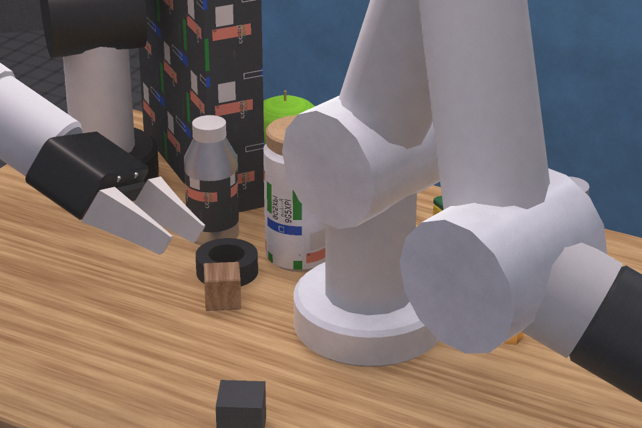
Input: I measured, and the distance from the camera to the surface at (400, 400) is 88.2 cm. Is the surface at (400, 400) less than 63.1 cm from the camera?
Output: no
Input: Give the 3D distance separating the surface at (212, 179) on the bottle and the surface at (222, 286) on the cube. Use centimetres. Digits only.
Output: 8.5
